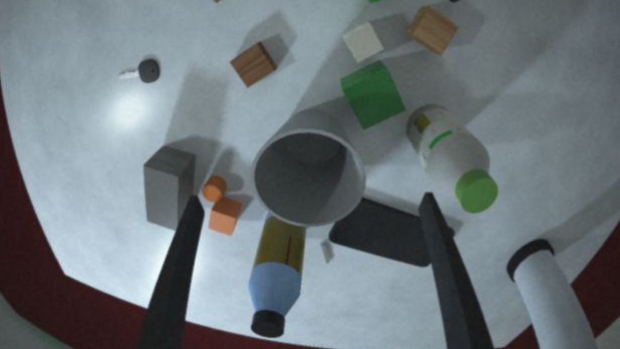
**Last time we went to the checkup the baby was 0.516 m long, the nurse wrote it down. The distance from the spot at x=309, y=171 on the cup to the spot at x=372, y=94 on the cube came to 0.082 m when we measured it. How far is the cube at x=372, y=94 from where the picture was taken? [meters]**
0.177

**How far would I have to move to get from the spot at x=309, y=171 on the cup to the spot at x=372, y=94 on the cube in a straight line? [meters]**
0.082

